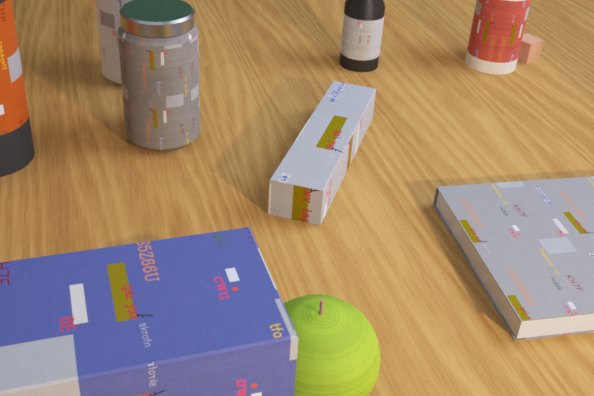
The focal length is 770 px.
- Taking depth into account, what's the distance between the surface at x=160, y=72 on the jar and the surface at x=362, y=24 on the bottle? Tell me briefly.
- About 28.5cm, straight-line.
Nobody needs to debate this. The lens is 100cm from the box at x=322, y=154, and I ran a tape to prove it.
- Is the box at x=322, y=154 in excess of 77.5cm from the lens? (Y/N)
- Y
